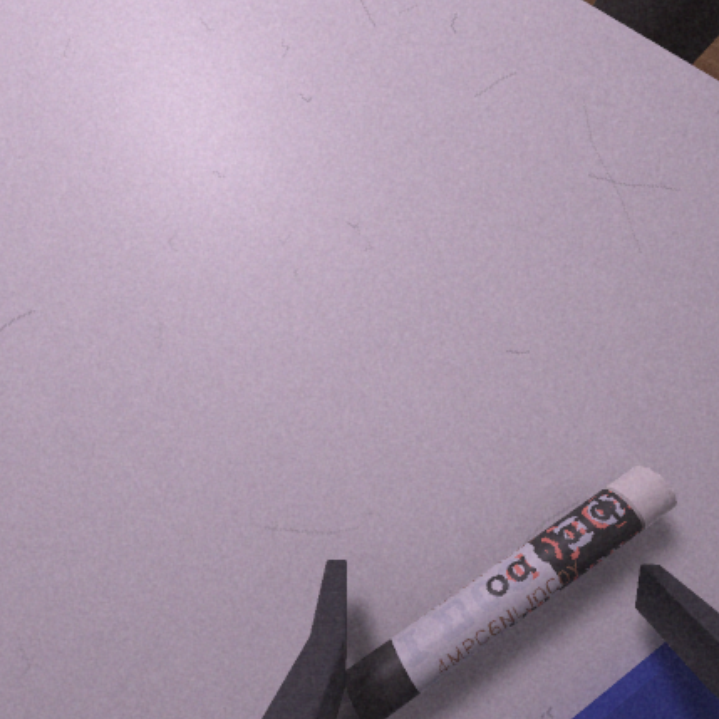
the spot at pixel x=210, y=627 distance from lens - 112 millimeters
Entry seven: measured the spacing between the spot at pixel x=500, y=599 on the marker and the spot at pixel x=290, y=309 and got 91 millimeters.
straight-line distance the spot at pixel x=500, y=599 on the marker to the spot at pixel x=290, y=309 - 91 millimeters
